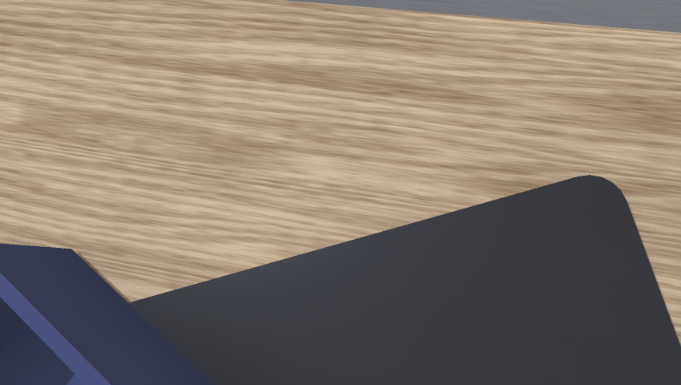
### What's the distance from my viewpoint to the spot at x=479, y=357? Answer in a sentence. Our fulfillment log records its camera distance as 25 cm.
Seen from the camera, the spot at x=479, y=357 lies at a depth of 25 cm.

